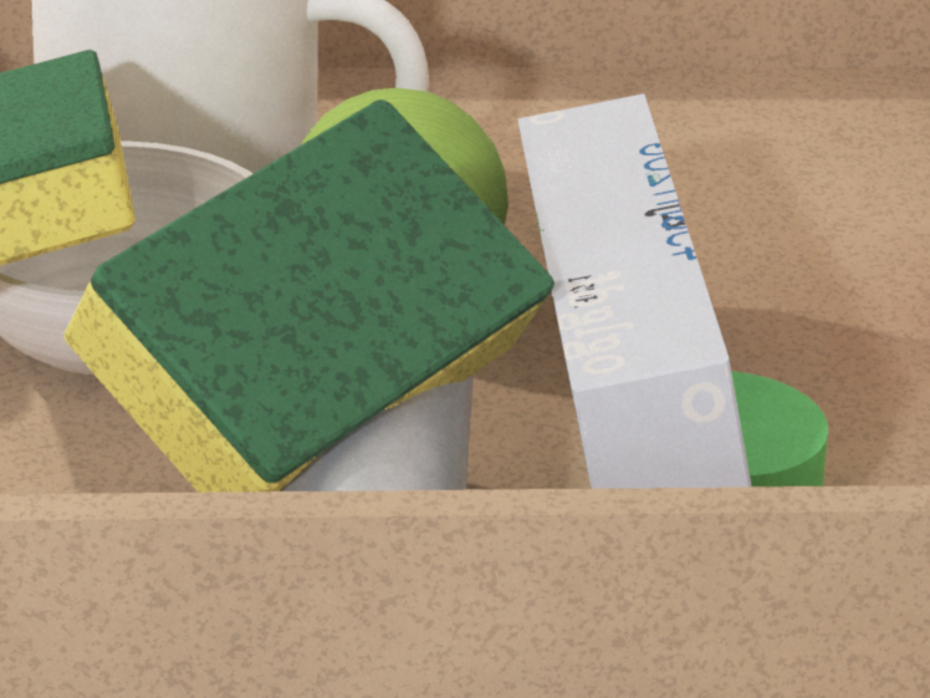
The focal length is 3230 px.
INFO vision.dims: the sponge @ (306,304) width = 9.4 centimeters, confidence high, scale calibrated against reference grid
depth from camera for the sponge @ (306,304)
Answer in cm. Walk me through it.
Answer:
Real span ≈ 9.4 cm (as stated)
Edge pixels: (234, 184), (372, 416)
Apparent span = √((372 − 234)² + (416 − 184)²) = 270 px
Distance = focal length × real span / apparent span = 3230 × 9.4 / 270 = 112.5 cm
